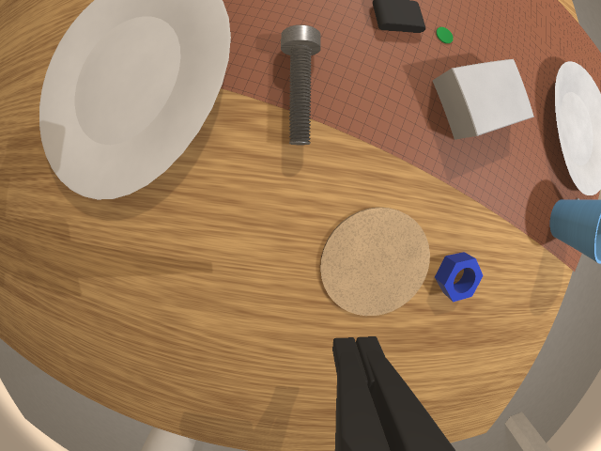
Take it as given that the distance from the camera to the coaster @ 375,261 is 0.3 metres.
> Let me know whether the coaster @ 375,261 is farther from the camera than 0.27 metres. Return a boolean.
True
